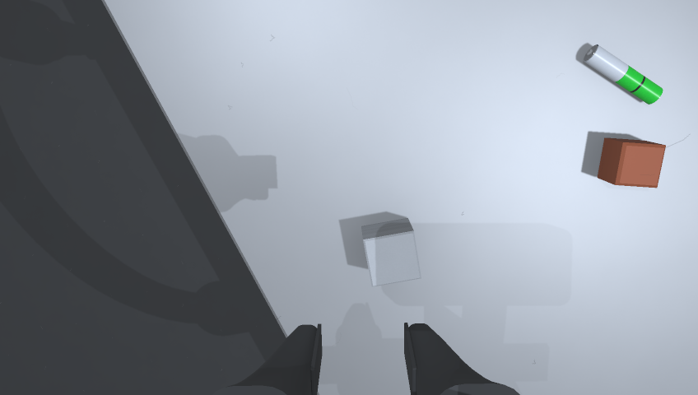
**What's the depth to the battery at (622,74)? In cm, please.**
about 27.9 cm

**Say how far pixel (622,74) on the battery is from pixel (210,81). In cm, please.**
about 21.9 cm

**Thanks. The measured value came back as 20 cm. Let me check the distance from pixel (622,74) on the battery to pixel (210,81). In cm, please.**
20 cm

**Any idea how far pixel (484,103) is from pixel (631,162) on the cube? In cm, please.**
about 7.5 cm

